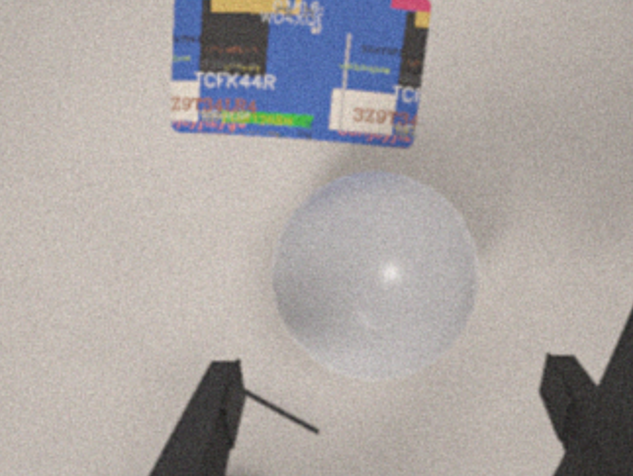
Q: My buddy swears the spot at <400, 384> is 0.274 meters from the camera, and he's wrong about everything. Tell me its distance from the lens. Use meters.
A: Approx. 0.239 meters.
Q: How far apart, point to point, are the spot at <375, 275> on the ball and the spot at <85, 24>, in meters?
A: Approx. 0.137 meters.
